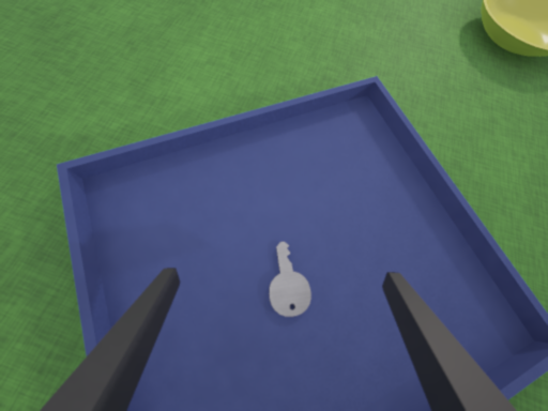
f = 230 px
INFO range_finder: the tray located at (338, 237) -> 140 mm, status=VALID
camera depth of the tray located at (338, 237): 140 mm
